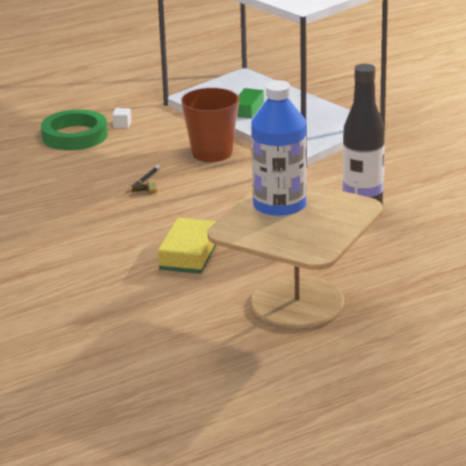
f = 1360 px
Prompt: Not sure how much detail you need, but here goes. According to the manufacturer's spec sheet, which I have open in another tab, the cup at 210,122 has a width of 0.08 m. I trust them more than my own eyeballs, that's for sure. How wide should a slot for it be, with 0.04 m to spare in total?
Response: 0.12 m.

